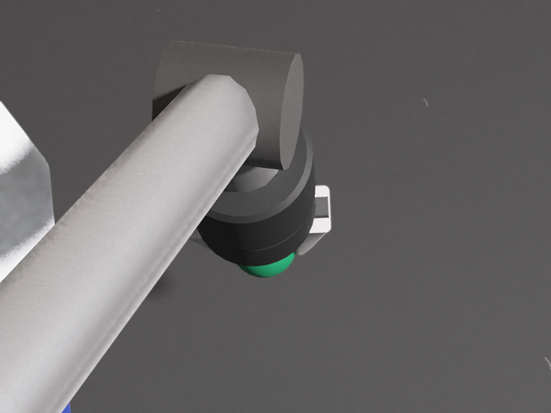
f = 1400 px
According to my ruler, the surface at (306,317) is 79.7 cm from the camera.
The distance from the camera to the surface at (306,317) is 79.7 cm.
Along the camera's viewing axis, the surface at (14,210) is 53.7 cm out.
